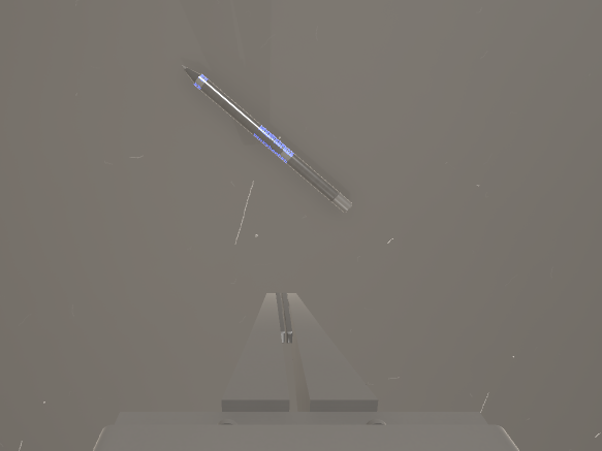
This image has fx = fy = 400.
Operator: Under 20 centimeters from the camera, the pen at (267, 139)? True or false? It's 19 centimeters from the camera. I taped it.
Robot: true
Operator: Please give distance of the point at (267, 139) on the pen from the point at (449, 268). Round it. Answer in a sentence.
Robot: It comes to 12 centimeters.
